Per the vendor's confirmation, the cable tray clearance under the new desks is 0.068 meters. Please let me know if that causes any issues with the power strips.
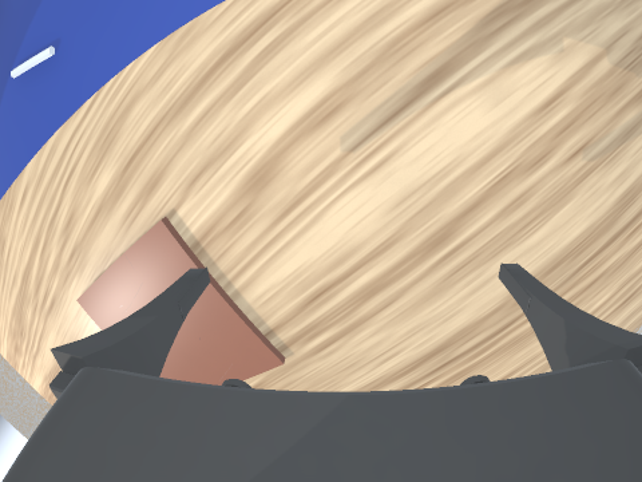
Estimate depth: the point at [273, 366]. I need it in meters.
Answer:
0.192 meters.
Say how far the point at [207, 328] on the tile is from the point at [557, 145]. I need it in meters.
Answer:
0.216 meters.
